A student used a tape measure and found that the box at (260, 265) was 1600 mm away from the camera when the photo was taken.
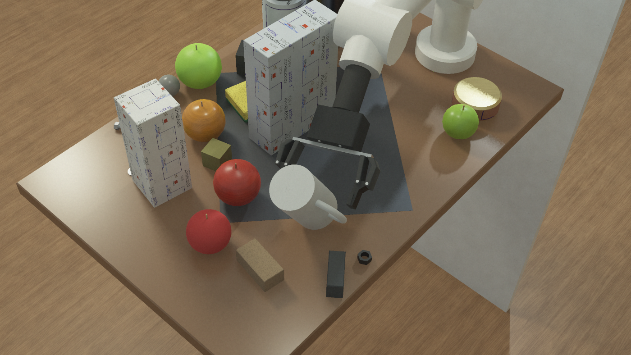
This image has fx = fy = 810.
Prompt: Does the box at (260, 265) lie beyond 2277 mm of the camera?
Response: No.

